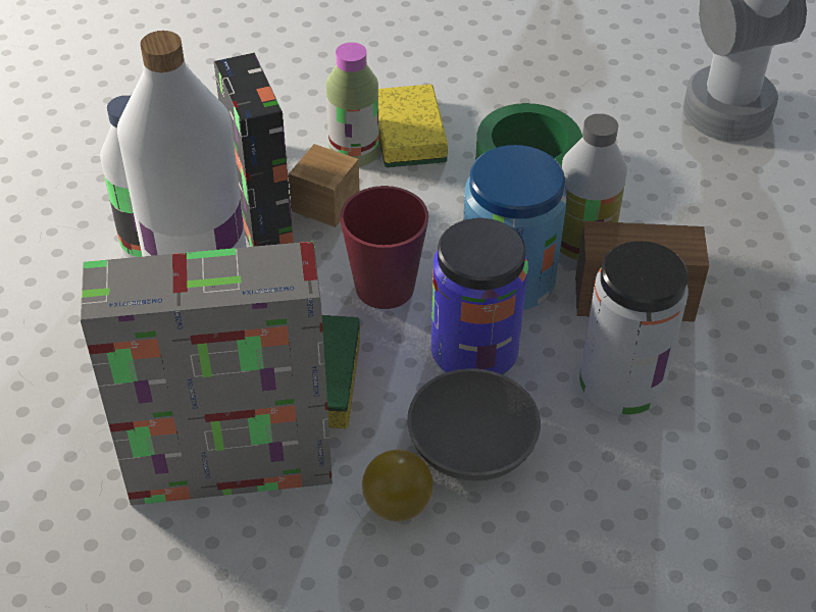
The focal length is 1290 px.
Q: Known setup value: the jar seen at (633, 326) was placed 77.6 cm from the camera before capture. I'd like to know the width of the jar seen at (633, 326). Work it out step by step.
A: Depth: about 77.6 cm (given)
Edge pixels: (588, 319), (677, 336)
Size in pixels = sqrt((677 - 588)^2 + (336 - 319)^2) = 91 px
True size = depth * size in pixels / focal length = 77.6 * 91 / 1290 = 5.5 cm
